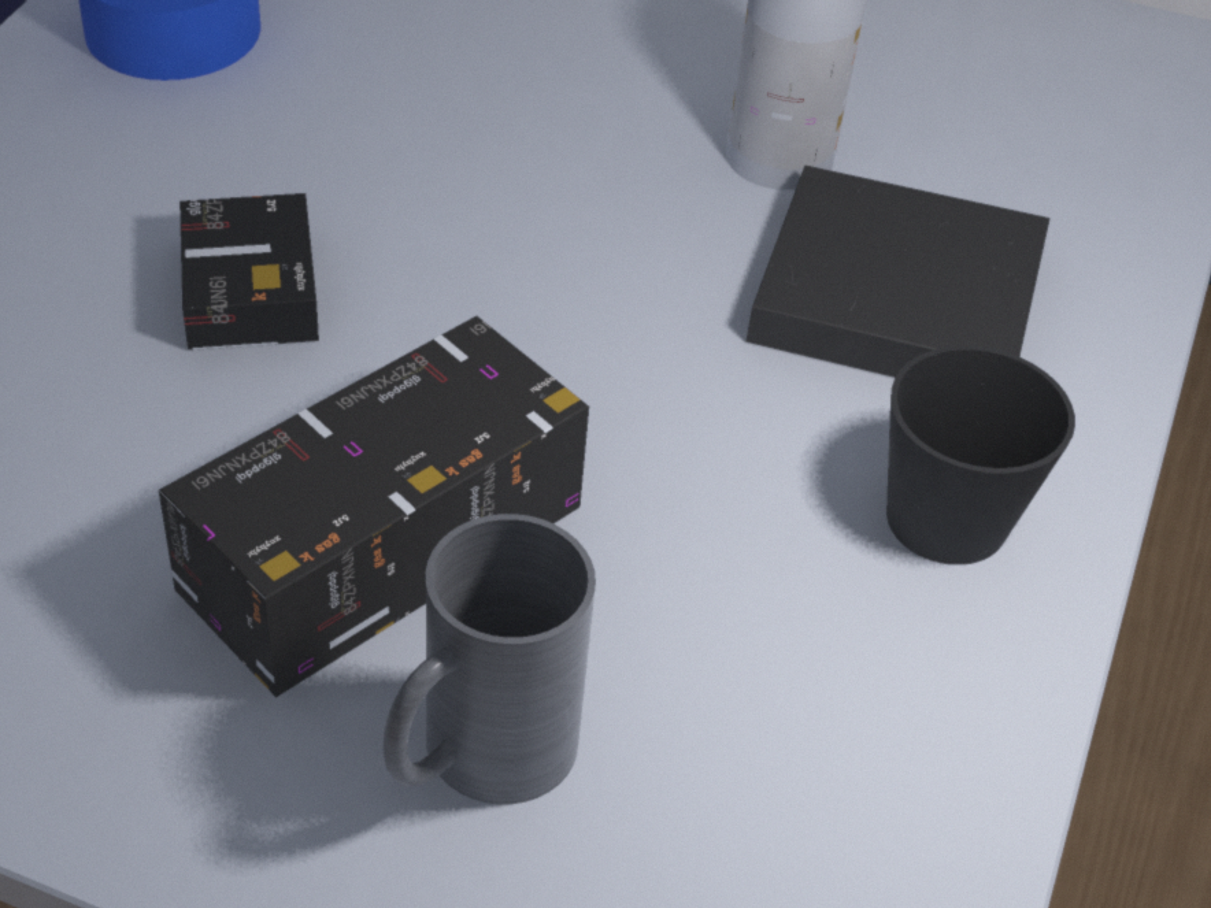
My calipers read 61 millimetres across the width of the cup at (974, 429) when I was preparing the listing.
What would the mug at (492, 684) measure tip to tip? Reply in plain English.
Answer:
It's 96 millimetres long.
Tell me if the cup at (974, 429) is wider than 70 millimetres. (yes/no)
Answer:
No
